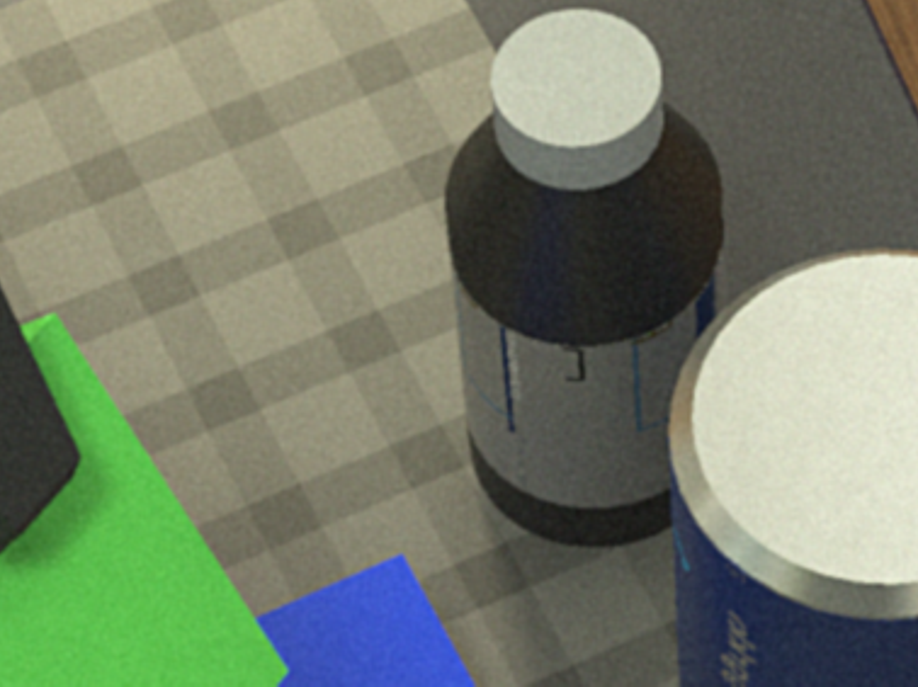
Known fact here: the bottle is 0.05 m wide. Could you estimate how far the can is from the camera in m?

0.839 metres.

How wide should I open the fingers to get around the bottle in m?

0.05 metres.

